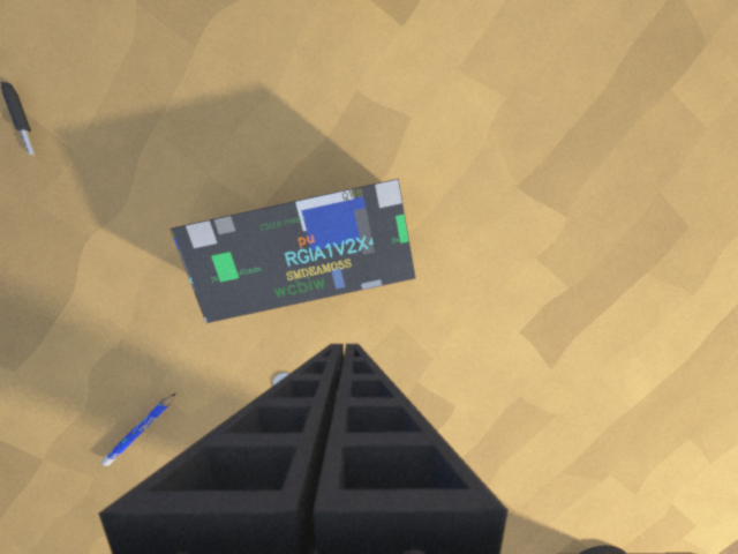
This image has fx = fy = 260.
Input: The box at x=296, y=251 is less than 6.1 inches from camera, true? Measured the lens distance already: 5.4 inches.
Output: yes
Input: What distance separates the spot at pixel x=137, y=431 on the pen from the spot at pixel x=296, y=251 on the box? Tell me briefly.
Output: 7.8 inches
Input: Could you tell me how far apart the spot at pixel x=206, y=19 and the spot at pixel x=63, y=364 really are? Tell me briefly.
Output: 9.9 inches
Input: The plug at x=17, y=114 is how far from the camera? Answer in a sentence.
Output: The camera is 5.9 inches from the plug at x=17, y=114.
